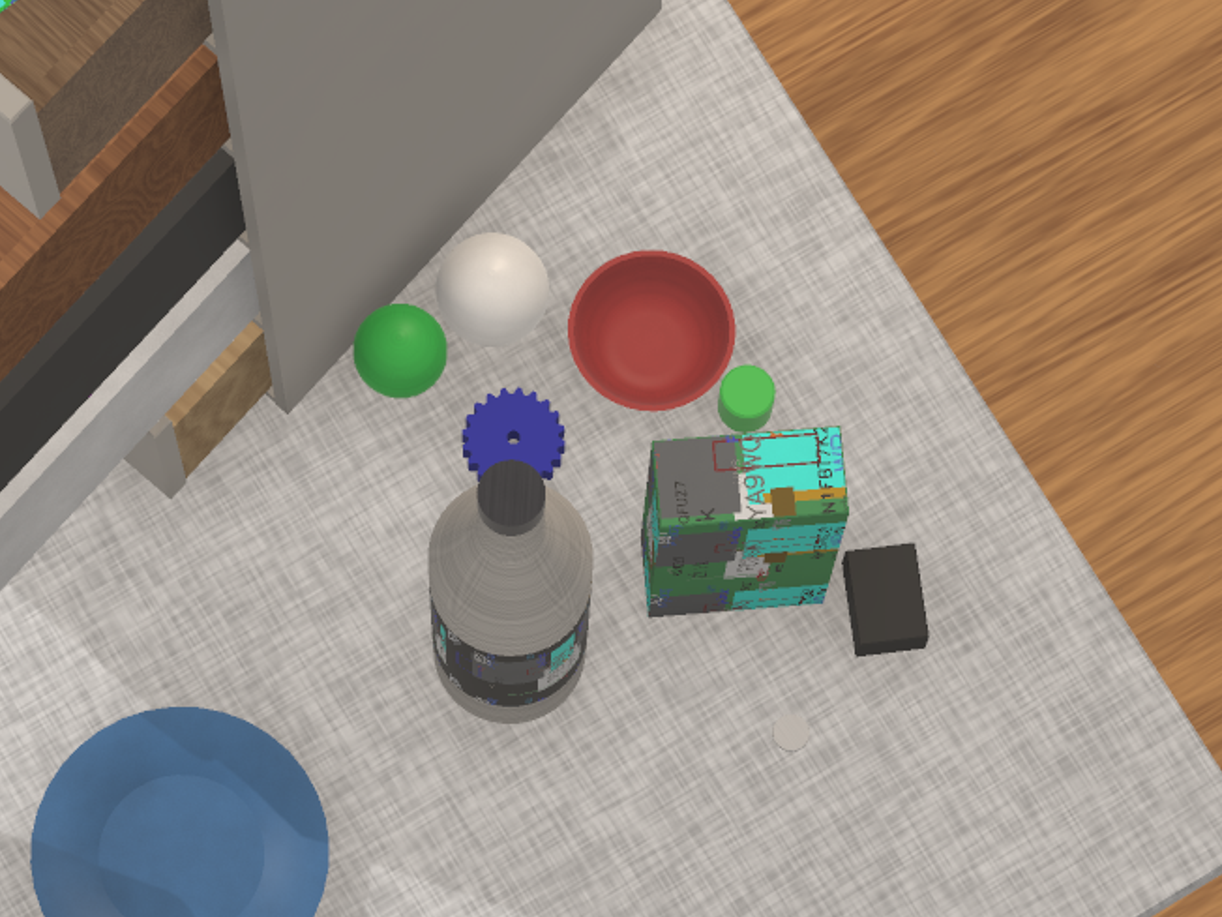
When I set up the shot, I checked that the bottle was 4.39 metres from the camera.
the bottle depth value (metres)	4.39
